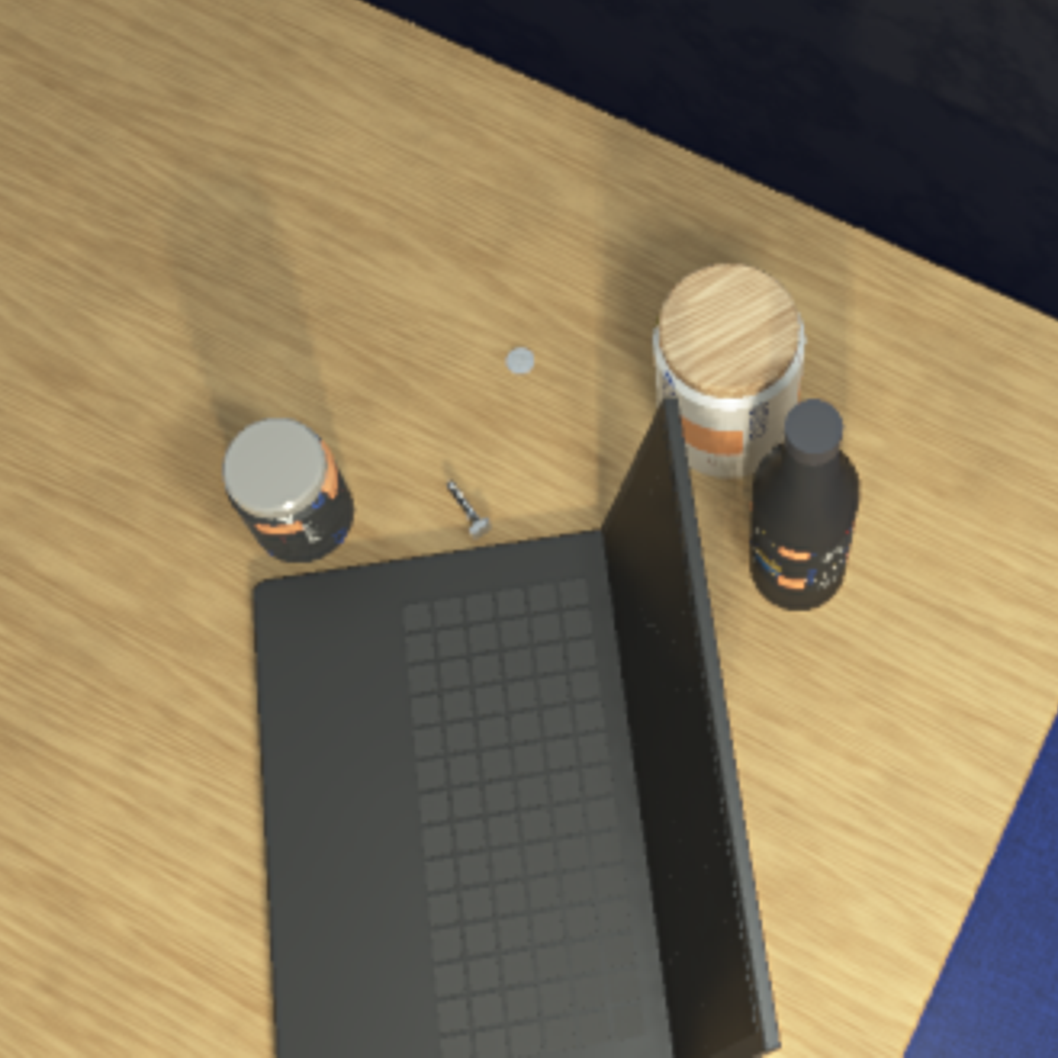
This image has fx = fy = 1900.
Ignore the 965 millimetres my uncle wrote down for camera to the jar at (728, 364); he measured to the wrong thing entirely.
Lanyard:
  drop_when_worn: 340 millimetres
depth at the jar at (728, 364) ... 1083 millimetres
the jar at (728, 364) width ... 82 millimetres
